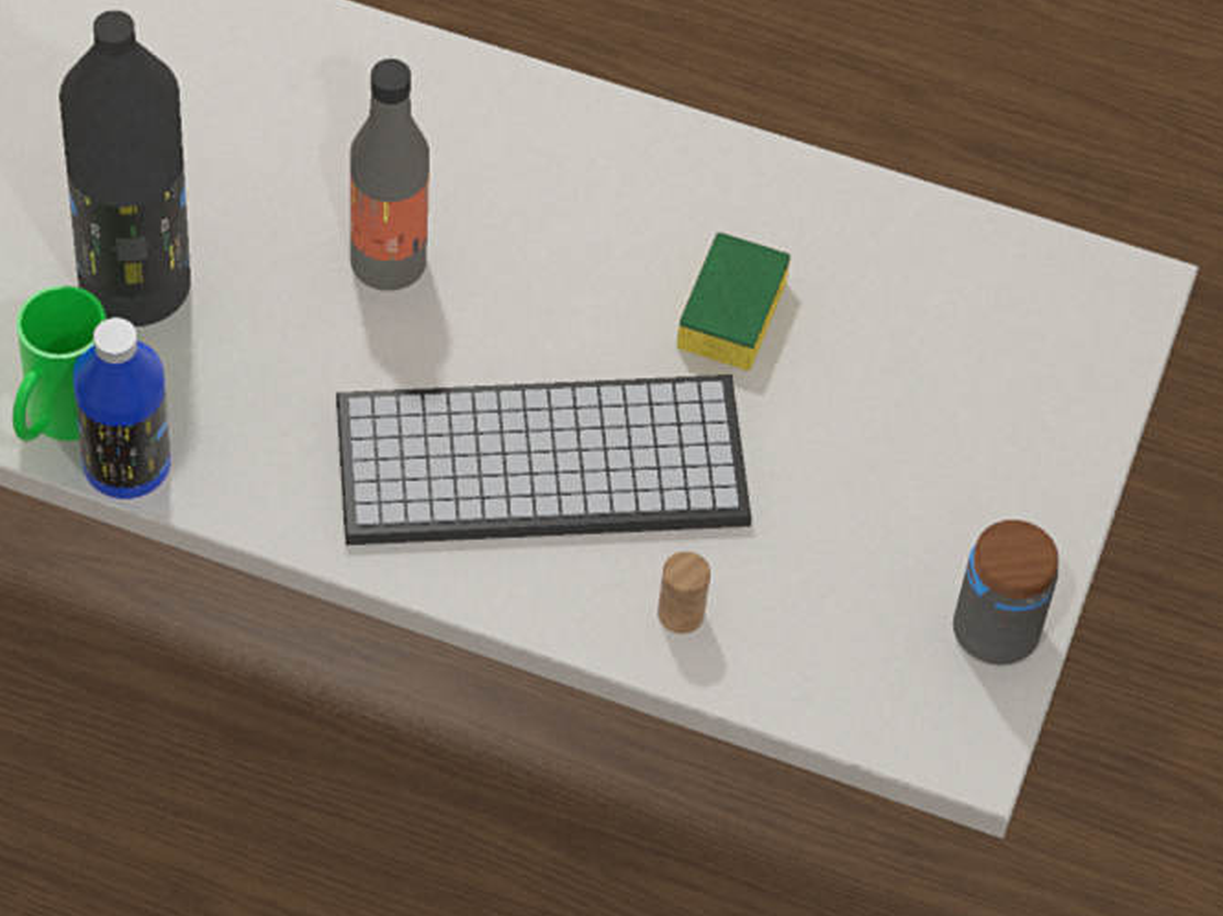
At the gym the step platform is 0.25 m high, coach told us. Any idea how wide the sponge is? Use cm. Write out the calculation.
Distance ≈ 284.6 cm
Endpoints: (695, 285), (772, 316)
Apparent size = sqrt((772 - 695)^2 + (316 - 285)^2) = 83 px
Focal length ≈ 3740 px
Physical size = distance * apparent size / focal length = 284.6 * 83 / 3740 = 6.3 cm
